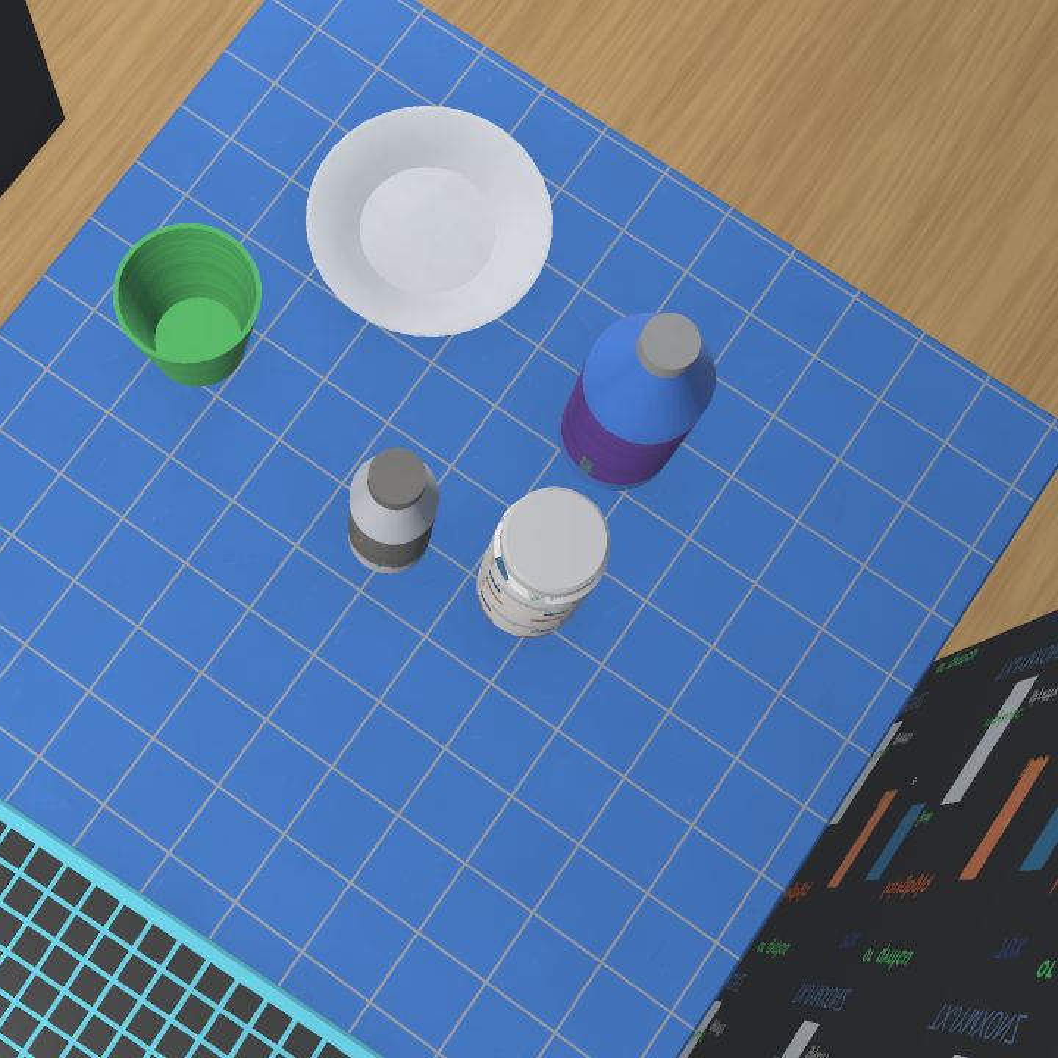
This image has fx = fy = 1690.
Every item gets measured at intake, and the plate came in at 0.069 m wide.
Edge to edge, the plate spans 0.069 m.
